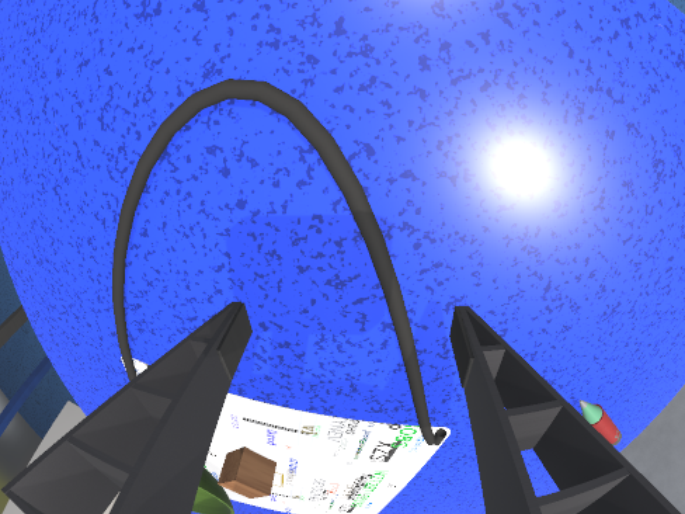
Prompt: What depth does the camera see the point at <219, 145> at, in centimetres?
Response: 10

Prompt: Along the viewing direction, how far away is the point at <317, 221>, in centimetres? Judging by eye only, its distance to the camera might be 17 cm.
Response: 11

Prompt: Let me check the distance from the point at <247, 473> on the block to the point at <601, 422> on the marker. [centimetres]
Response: 25

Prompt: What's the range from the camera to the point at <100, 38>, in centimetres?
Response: 8

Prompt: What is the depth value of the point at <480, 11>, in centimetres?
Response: 7

